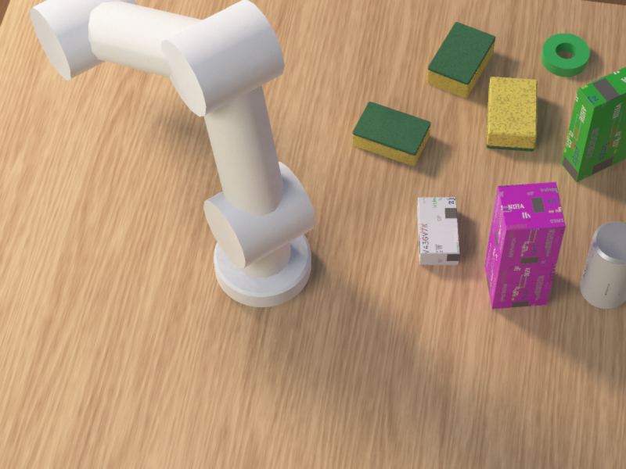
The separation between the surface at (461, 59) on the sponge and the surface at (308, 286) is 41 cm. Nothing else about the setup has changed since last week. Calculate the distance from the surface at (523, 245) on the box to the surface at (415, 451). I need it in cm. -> 28
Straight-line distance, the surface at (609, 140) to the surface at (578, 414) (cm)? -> 38
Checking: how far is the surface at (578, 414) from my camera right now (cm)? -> 179
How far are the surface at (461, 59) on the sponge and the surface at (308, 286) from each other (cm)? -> 41
